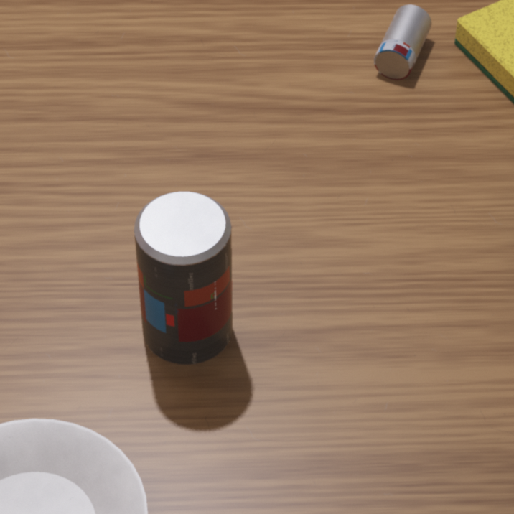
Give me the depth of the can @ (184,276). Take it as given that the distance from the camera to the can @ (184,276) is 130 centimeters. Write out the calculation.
Depth = 130.0 cm, as given
No estimate is needed, so the answer is 130.0 cm.
